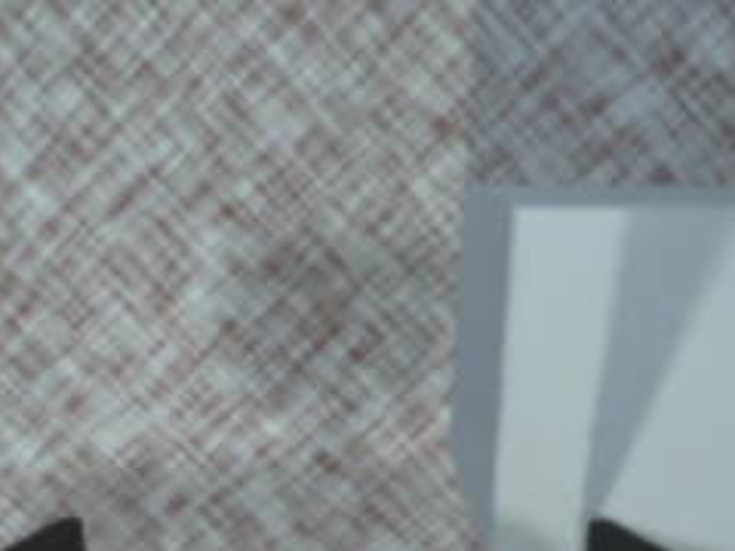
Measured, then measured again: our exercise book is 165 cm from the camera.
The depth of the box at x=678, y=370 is 14 cm.
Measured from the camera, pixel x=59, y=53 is 18 cm away.
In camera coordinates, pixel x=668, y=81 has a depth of 18 cm.
